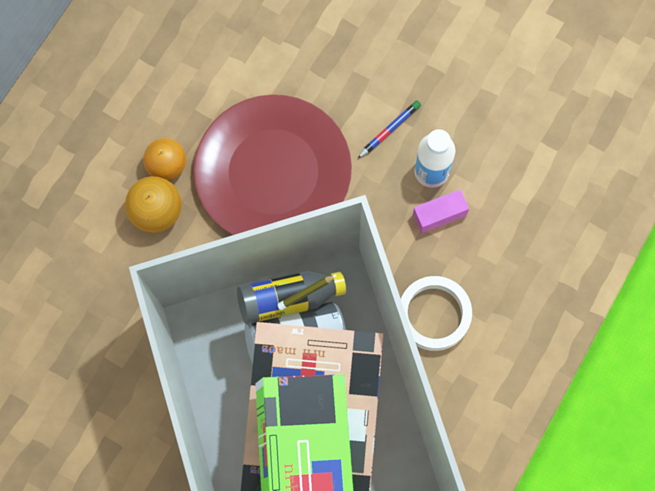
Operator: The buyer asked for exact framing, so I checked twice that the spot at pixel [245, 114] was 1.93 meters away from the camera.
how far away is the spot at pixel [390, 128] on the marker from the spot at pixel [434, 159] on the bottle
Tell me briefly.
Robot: It comes to 0.15 meters.
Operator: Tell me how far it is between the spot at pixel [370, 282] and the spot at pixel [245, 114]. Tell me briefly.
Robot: Straight line: 0.35 meters.
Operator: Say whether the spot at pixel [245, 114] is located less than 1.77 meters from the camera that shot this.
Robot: No
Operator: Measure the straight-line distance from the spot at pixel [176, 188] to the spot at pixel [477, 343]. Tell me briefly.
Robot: Straight line: 0.54 meters.
